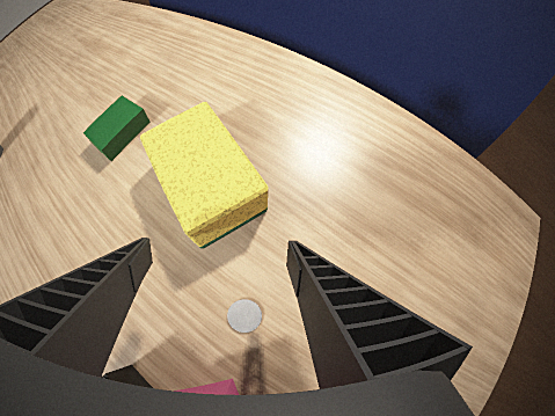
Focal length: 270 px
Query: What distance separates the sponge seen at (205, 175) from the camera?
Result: roughly 0.159 metres
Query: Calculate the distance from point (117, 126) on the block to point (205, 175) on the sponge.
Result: roughly 0.111 metres
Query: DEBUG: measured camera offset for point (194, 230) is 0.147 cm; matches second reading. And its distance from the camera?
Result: About 0.147 metres, going by the photo. Is 0.147 cm a typo?
